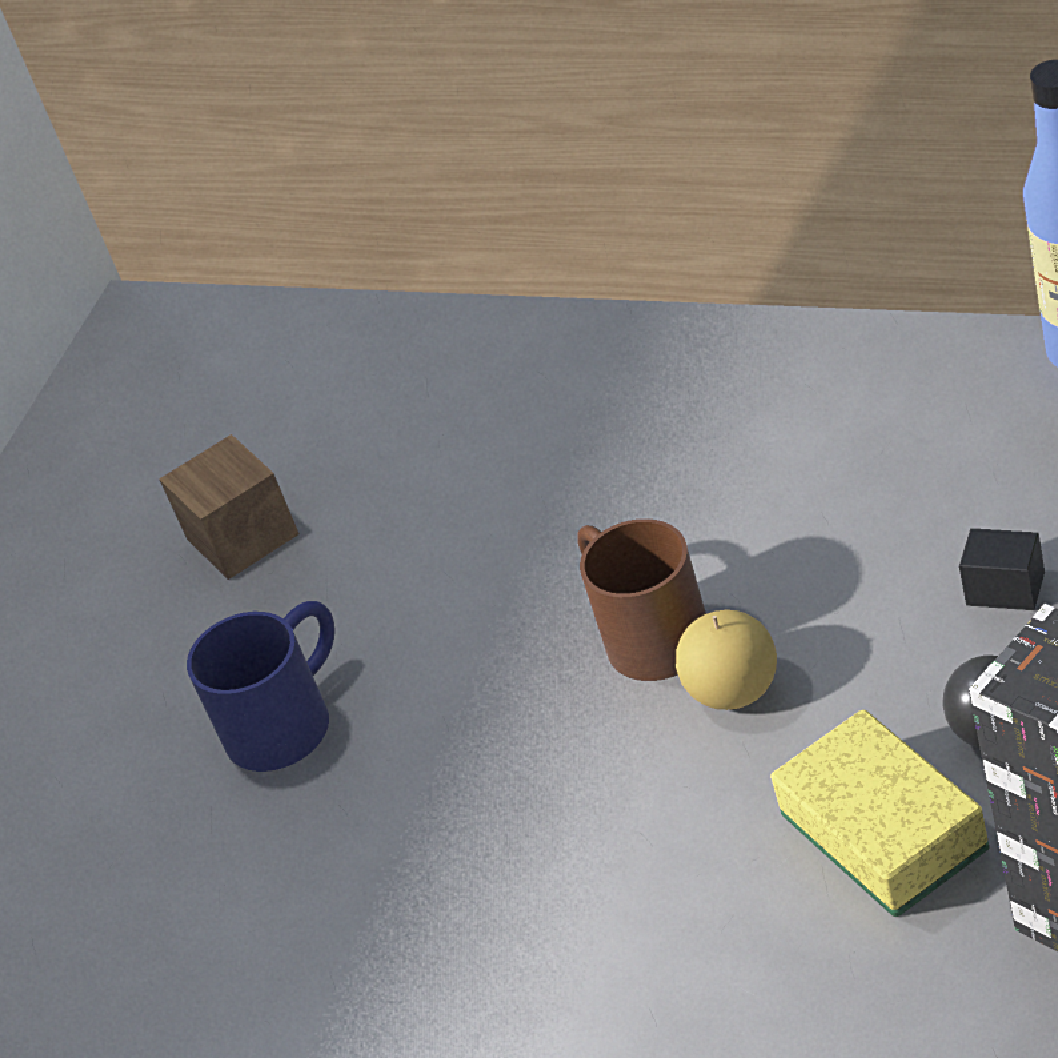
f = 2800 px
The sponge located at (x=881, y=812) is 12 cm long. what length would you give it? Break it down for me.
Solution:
Real size = 12.0 cm (from the question)
Answer: 12.0 cm
